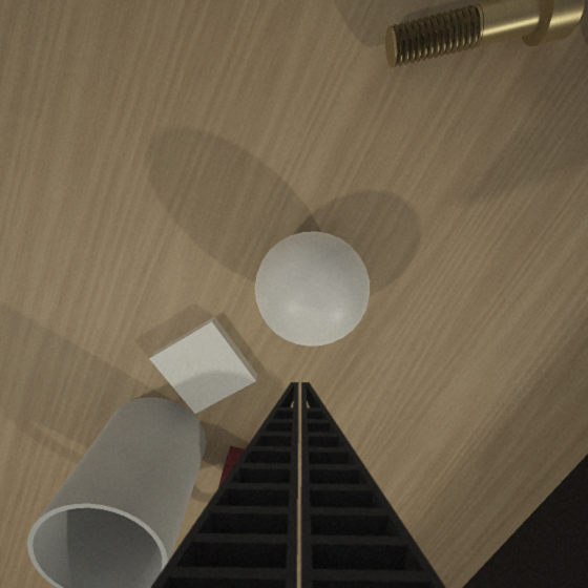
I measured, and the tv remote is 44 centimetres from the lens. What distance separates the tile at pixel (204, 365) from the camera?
28 centimetres

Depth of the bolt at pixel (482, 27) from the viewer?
19 centimetres

